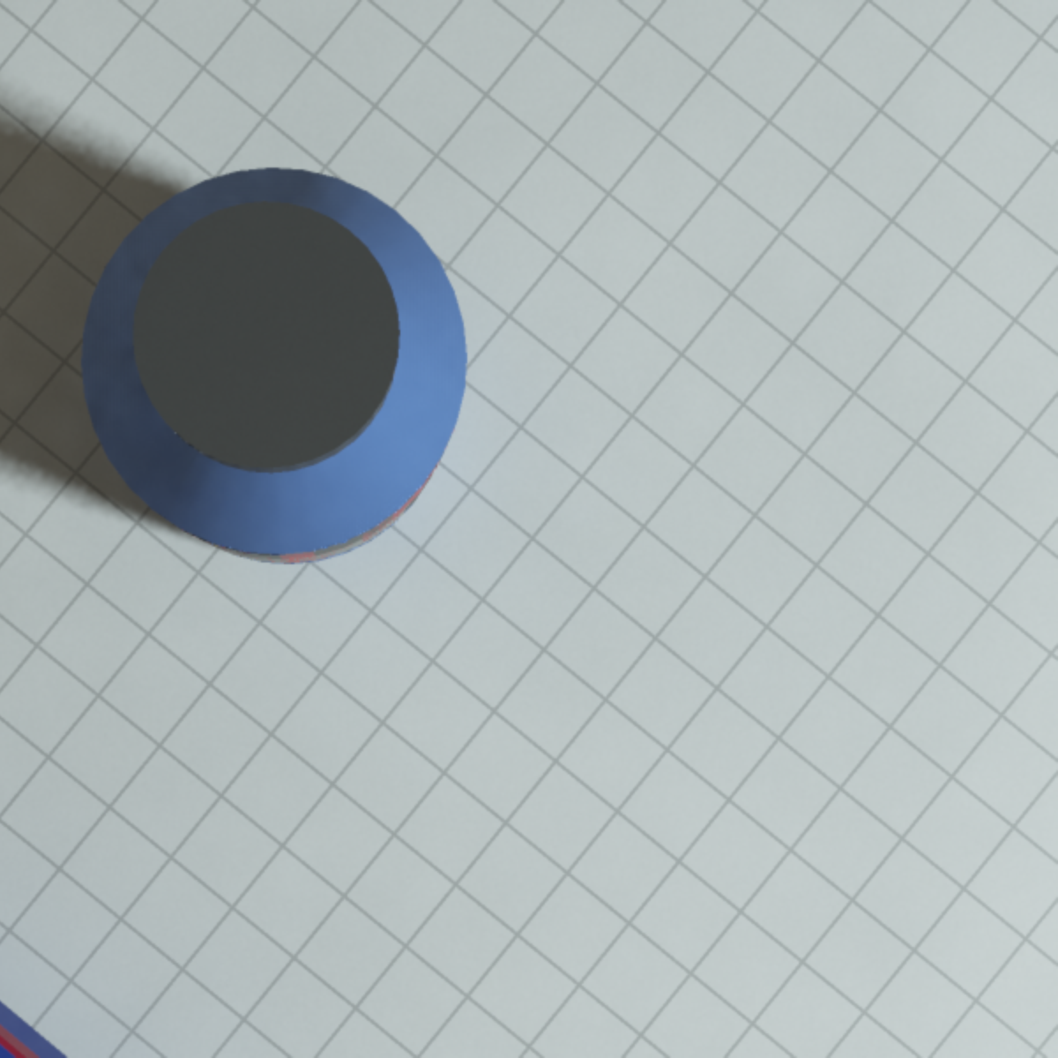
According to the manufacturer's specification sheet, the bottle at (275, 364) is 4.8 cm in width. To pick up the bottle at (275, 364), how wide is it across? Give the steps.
Physical size = 4.8 cm (as stated)
Answer: 4.8 cm
